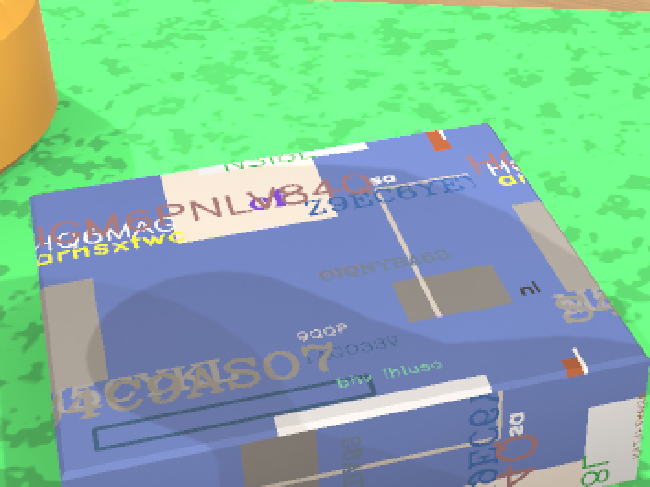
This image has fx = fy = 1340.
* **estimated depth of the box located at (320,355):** 0.202 metres
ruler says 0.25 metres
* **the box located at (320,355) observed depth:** 0.25 metres
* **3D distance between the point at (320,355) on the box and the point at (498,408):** 0.035 metres
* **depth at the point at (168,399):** 0.242 metres
